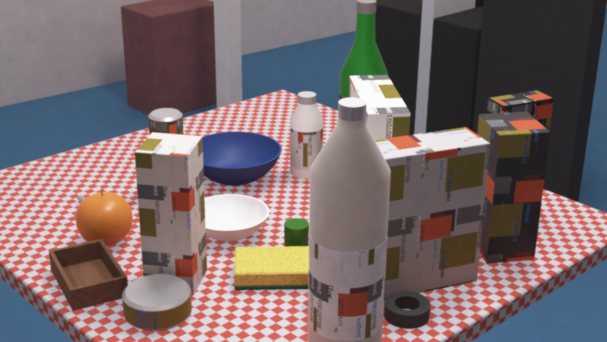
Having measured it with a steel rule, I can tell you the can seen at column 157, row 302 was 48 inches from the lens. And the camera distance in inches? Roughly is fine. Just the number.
48
